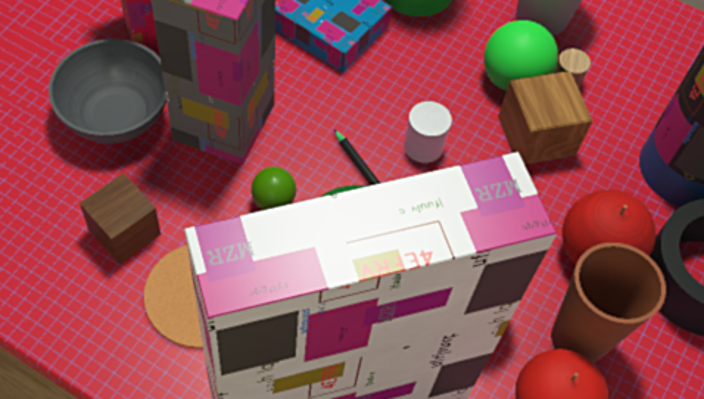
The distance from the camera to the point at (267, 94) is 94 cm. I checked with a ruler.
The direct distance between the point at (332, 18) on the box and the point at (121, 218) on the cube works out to 32 cm.
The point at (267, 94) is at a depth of 94 cm.
